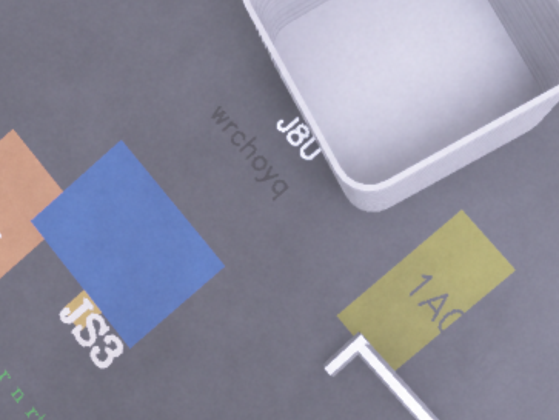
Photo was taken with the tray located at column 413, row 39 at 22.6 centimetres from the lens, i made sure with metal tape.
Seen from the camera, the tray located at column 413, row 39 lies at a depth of 22.6 centimetres.
